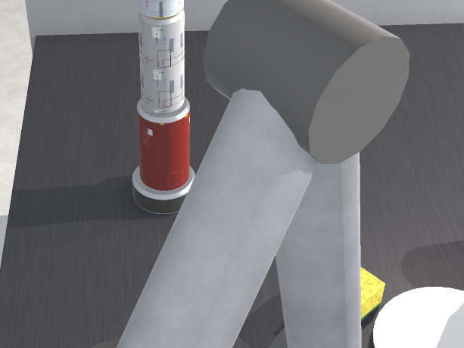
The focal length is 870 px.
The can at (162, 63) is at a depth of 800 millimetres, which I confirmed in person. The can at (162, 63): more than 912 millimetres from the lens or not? No.
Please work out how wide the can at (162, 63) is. 41 millimetres.
